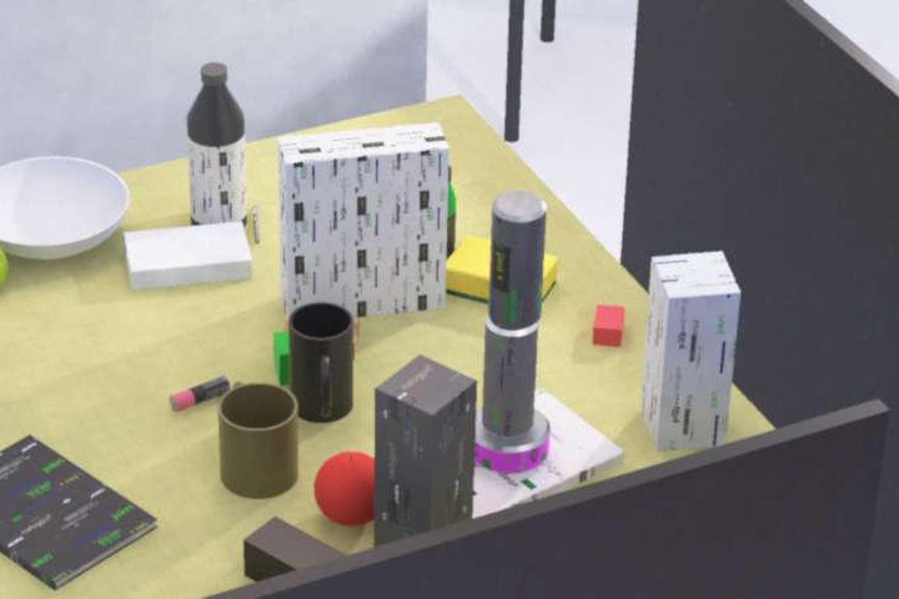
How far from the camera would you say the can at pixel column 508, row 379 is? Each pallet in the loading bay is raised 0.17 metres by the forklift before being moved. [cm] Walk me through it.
Actual size ≈ 5.1 cm
Opposite edges: (483, 375), (534, 377)
Apparent size = √((534 - 483)² + (377 - 375)²) = 51 px
Focal length ≈ 2740 px
Distance = focal length × actual size / apparent size = 2740 × 5.1 / 51 = 274.0 cm
